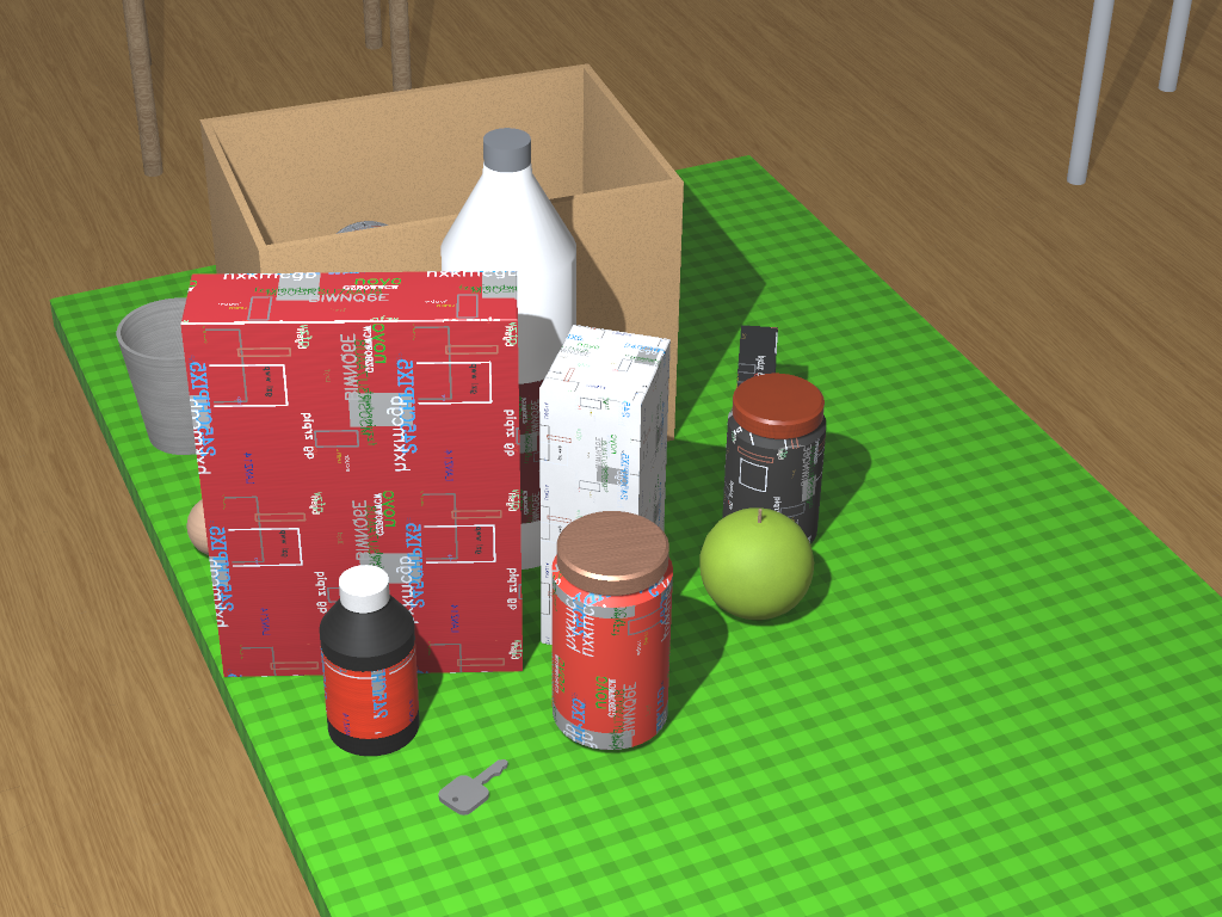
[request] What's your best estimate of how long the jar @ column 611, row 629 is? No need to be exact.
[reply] 15 cm
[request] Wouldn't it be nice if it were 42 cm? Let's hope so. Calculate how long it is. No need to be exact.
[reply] 15 cm
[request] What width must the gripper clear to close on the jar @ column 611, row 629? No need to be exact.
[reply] 7 cm
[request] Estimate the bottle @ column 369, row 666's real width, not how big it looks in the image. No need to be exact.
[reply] 6 cm
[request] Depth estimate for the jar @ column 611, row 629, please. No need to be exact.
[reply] 128 cm
